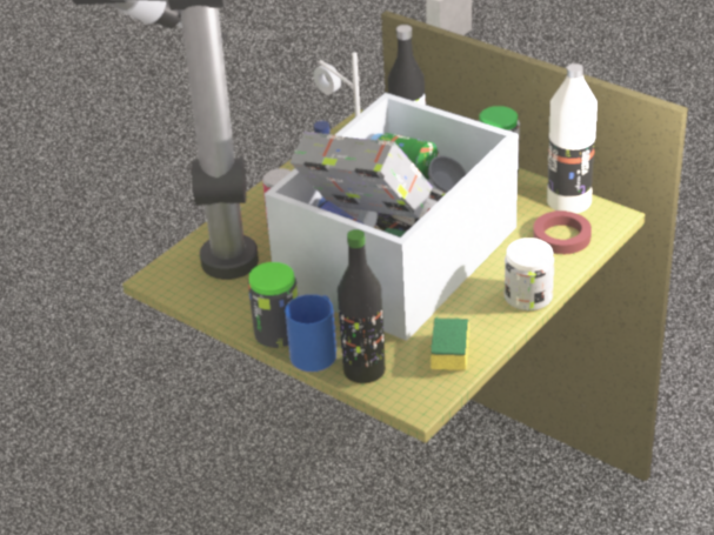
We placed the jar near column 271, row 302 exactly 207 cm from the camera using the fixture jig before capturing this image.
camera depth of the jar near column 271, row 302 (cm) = 207
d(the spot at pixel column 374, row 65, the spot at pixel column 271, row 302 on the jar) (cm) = 207
